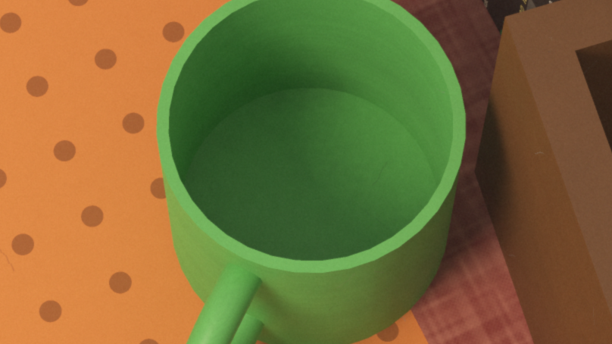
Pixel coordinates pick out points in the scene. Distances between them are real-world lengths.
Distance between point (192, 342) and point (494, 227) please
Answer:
As the crow flies, point (192, 342) to point (494, 227) is 112 mm.
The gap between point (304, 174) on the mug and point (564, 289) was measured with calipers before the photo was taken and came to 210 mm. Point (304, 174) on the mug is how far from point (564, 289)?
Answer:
A string stretched from point (304, 174) on the mug to point (564, 289) would measure 210 mm.
